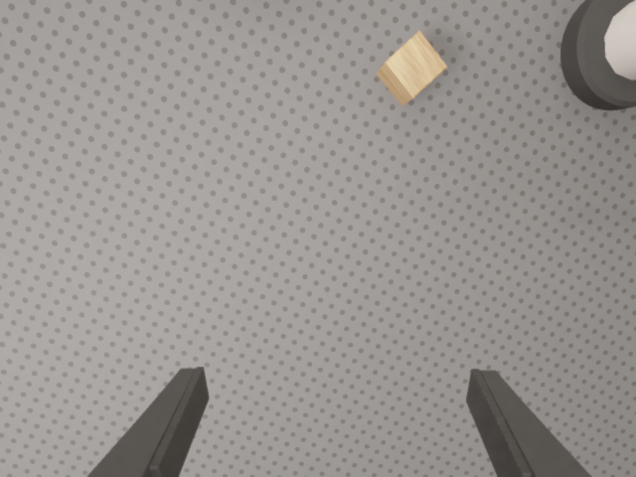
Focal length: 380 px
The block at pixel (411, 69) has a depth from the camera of 0.252 metres.
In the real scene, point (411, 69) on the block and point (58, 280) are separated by 0.305 metres, point to point.
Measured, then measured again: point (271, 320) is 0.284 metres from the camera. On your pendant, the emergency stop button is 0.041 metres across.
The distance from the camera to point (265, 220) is 0.271 metres.
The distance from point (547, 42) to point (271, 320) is 0.279 metres.
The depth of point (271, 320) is 0.284 metres.
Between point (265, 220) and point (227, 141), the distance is 0.06 metres.
